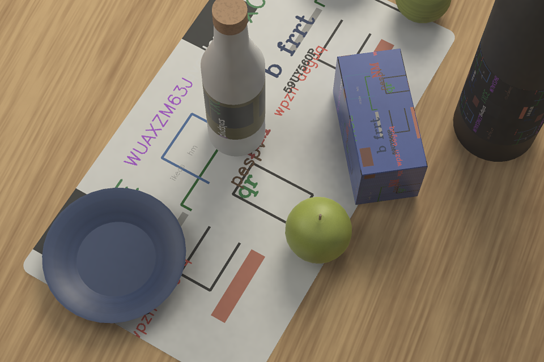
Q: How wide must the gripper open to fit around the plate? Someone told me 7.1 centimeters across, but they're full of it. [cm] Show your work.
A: Depth ≈ 101.2 cm
Endpoints: (42, 255), (185, 255)
Span in the image = 185 − 42 = 143 px
Focal length ≈ 1040 px
Actual span = depth × span in the image ÷ focal length = 101.2 × 143 ÷ 1040 = 13.9 cm
